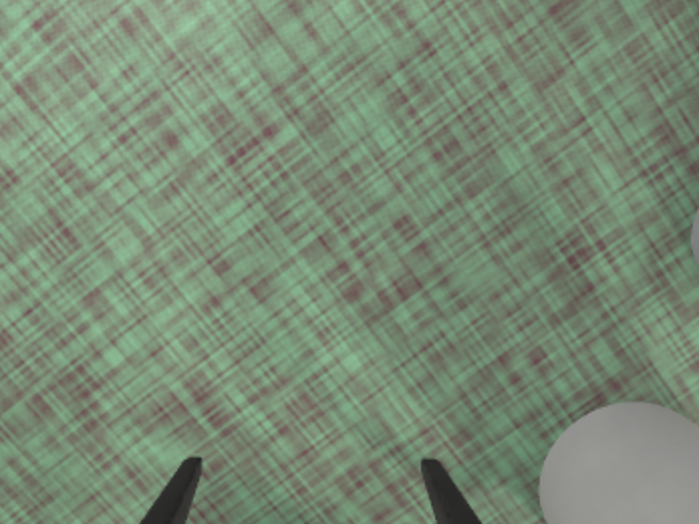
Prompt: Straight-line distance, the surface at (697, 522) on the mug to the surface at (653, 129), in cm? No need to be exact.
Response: 16 centimeters

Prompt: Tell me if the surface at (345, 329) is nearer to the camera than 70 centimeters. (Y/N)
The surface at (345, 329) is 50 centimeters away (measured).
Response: Y

